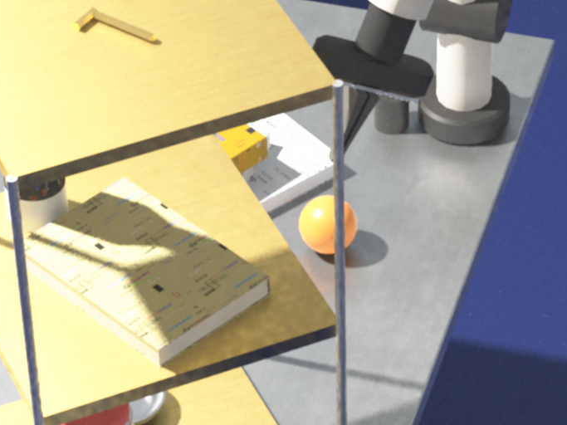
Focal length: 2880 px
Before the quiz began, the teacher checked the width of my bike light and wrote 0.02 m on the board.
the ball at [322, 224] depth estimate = 3.2 m
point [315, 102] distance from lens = 2.53 m
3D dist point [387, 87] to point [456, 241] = 0.49 m
